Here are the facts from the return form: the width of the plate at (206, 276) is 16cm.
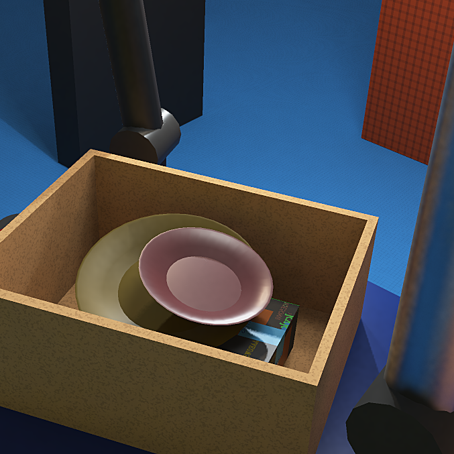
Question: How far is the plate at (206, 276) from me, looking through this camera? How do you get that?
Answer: Physical span ≈ 16.0 cm, as given
Edge pixels: (139, 257), (272, 295)
Span in the image = √((272 − 139)² + (295 − 257)²) = 138 px
Focal length ≈ 770 px
Distance = focal length × physical span ÷ span in the image = 770 × 16.0 ÷ 138 = 89.3 cm
